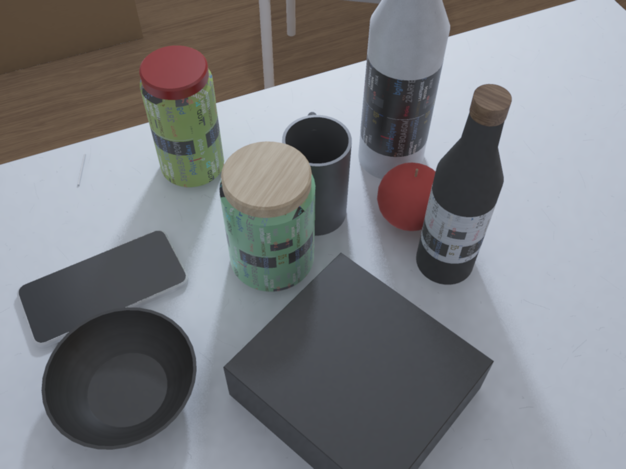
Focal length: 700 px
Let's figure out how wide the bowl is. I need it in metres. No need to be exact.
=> 0.13 metres
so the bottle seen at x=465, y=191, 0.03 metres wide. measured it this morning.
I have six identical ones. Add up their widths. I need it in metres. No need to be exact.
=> 0.18 metres
